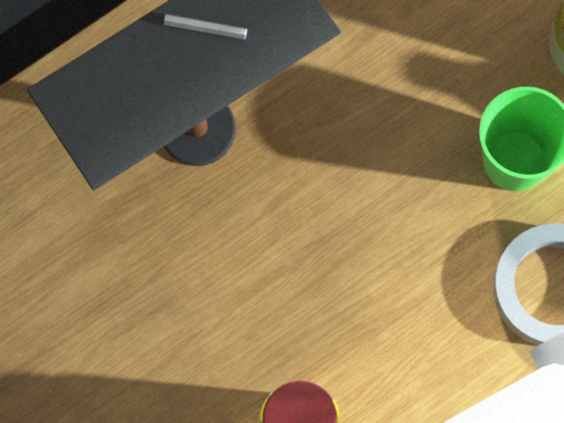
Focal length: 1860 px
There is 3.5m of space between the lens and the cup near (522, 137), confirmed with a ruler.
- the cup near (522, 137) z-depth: 3.5m
